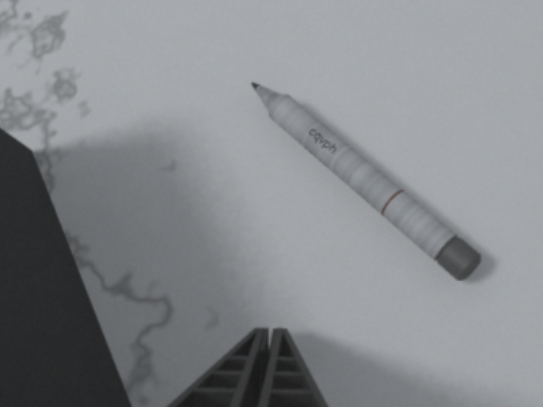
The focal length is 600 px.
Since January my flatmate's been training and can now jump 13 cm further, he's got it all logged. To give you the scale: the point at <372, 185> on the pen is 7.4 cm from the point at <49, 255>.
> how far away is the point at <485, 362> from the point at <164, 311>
Straight line: 7.1 cm.
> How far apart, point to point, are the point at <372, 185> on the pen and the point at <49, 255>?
7.4 cm
